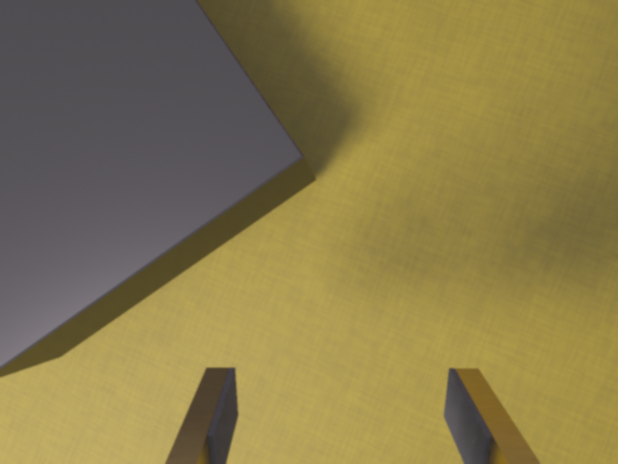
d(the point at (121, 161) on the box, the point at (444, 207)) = 17 centimeters.
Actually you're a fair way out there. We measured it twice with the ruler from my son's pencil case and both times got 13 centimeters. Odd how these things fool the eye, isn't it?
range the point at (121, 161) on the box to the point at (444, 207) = 13 centimeters.
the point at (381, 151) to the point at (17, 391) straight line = 21 centimeters.
